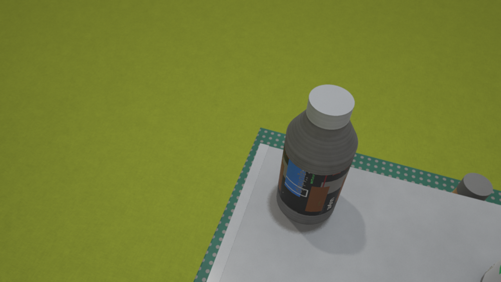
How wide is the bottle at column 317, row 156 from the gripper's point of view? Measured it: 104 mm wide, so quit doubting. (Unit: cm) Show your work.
Real size = 10.4 cm (from the question)
No estimate is needed, so the answer is 10.4 cm.
